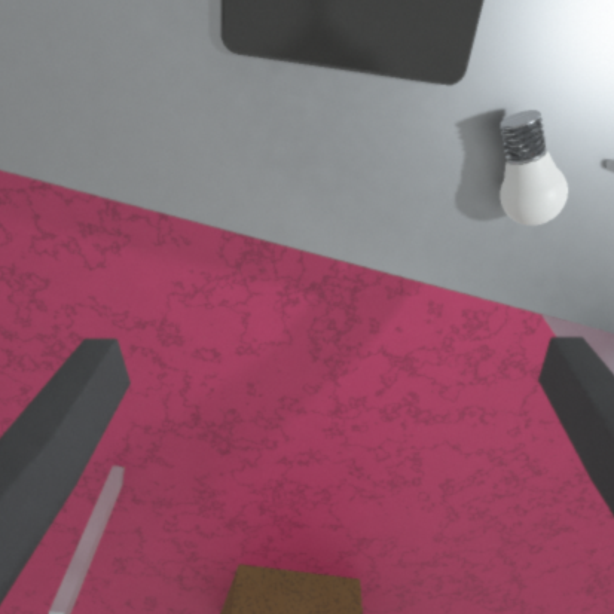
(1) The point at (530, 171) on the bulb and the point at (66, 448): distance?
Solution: around 0.301 meters
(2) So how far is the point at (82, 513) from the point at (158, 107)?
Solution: around 1.601 meters
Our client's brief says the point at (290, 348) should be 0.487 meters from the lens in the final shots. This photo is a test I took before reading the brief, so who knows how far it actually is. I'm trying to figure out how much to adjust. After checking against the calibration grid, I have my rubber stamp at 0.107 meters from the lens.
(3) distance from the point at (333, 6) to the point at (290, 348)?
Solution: around 0.976 meters
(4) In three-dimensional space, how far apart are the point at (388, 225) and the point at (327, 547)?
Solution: around 1.606 meters
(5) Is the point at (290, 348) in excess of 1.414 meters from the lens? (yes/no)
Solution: no
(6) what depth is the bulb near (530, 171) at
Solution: around 0.298 meters
